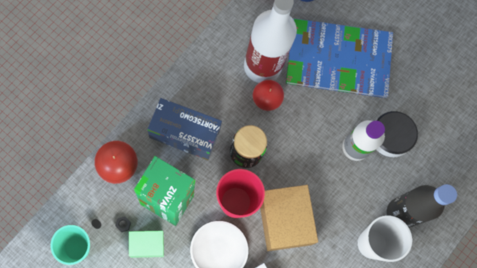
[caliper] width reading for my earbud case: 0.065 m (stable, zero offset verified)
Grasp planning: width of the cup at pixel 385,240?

0.086 m

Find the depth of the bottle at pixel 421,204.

1.146 m

